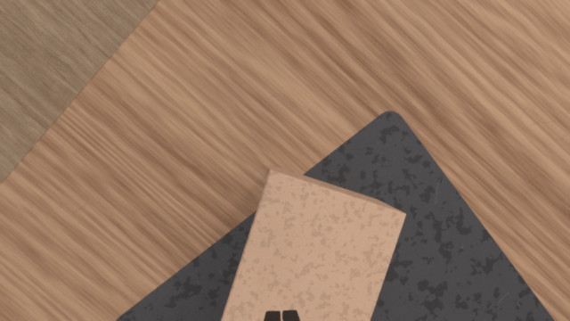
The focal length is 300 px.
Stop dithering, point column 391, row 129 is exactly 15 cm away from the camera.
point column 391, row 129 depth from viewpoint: 15 cm
